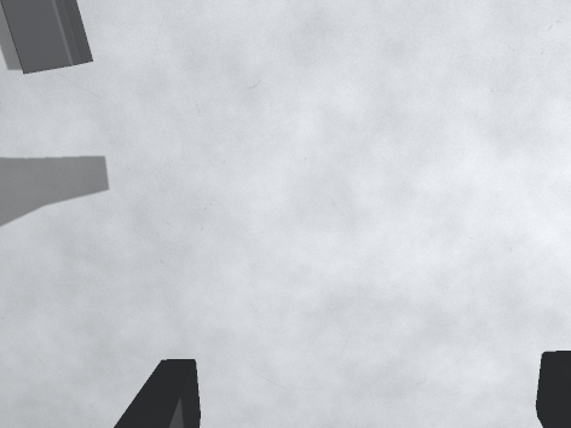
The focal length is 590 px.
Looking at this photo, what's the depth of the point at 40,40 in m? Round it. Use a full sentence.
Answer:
The range from the camera to the point at 40,40 is 0.29 metres.
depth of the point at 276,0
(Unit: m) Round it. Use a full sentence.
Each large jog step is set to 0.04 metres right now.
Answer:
Seen from the camera, the point at 276,0 lies at a depth of 0.3 metres.
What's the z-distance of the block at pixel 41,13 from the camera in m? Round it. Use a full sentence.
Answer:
The distance between the lens and the block at pixel 41,13 is 0.28 metres.
